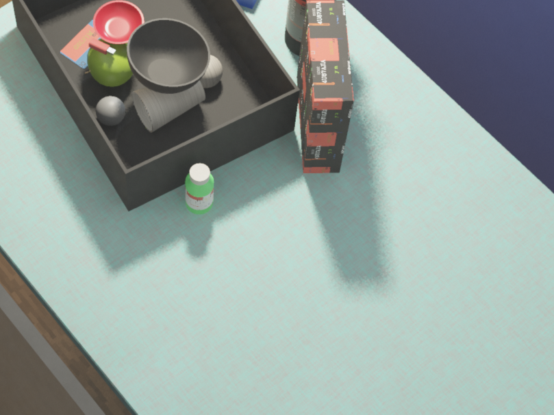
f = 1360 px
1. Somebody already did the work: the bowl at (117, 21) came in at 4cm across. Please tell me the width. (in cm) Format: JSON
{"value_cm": 4}
